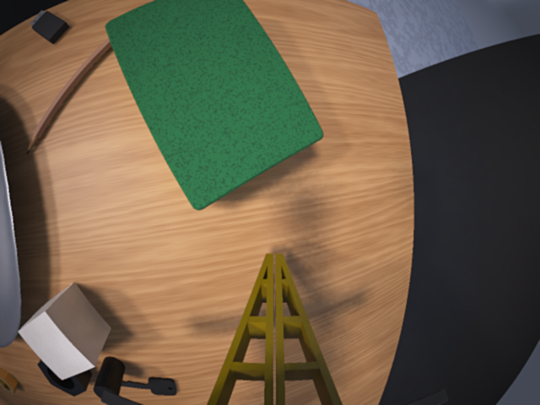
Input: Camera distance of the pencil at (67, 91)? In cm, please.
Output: 8.2 cm.
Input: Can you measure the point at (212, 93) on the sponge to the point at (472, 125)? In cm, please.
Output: 39.7 cm.
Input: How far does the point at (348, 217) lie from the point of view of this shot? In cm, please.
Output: 15.6 cm.
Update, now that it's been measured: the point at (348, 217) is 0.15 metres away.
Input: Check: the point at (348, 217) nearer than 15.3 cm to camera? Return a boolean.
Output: True
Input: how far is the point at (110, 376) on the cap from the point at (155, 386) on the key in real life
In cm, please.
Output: 4 cm.
